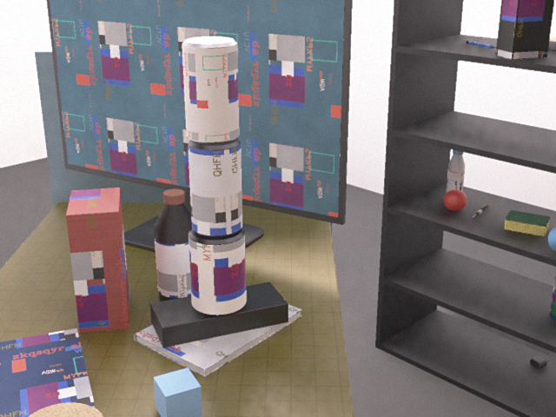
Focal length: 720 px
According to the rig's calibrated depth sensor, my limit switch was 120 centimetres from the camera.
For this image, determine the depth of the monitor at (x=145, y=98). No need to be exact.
125 centimetres.
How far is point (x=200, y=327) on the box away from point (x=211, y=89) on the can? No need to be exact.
31 centimetres.
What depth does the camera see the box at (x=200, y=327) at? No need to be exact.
95 centimetres.
